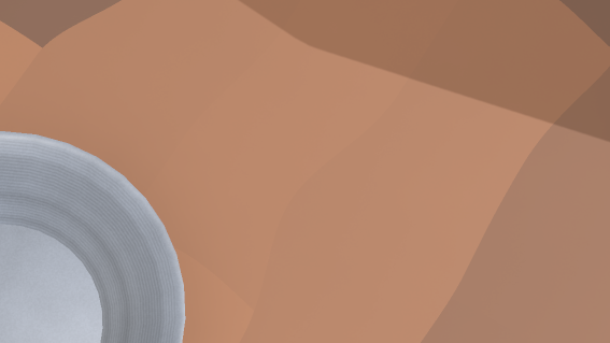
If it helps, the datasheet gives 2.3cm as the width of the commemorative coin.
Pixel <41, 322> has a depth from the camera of 89.2cm.
